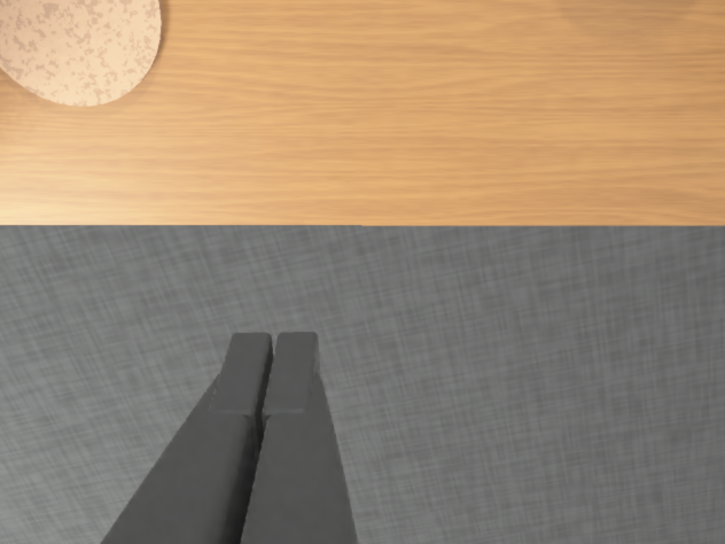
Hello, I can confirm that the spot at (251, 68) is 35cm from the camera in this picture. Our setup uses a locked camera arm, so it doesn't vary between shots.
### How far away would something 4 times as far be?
140cm.

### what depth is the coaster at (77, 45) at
Around 34.2cm.

